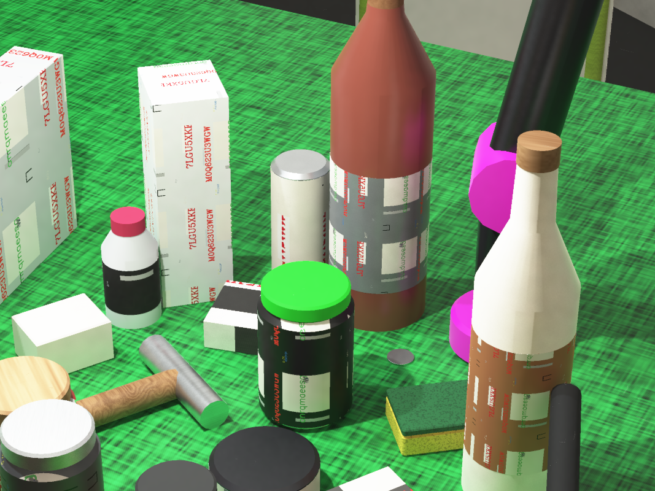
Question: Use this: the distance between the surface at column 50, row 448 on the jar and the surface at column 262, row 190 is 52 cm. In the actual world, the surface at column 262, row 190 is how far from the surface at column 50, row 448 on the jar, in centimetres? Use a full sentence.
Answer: A string stretched from the surface at column 50, row 448 on the jar to the surface at column 262, row 190 would measure 52 centimeters.

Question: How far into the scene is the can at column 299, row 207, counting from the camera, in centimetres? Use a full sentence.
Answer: The can at column 299, row 207 sits 118.2 centimeters from the camera.

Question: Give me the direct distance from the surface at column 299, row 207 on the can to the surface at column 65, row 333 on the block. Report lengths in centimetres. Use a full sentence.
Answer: The 3D distance between the surface at column 299, row 207 on the can and the surface at column 65, row 333 on the block comes to 19.1 centimeters.

